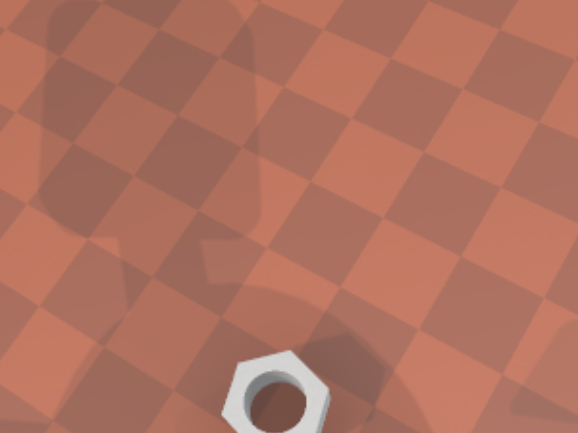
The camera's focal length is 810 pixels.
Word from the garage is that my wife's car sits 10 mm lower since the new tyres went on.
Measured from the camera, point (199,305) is 152 mm away.
